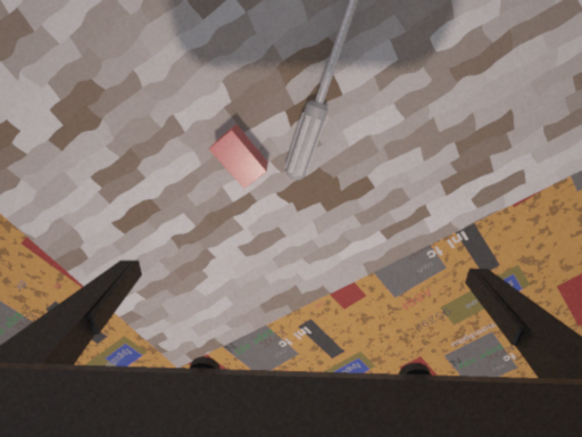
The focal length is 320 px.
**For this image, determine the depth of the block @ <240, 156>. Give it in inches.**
9

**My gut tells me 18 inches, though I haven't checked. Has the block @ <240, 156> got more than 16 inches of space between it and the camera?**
nope

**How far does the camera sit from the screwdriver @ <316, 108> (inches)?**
9

